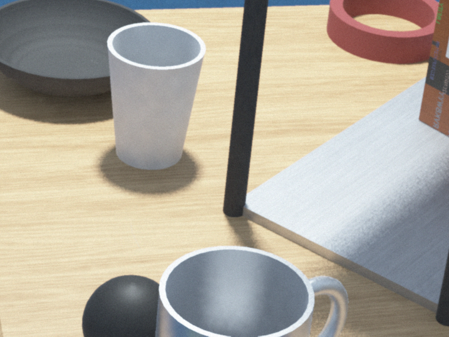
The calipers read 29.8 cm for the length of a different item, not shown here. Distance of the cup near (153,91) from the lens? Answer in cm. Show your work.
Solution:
Actual size ≈ 10.0 cm
Edge pixels: (156, 23), (156, 169)
Apparent size = 169 − 23 = 146 px
Focal length ≈ 1500 px
Distance = focal length × actual size ÷ apparent size = 1500 × 10.0 ÷ 146 = 102.7 cm
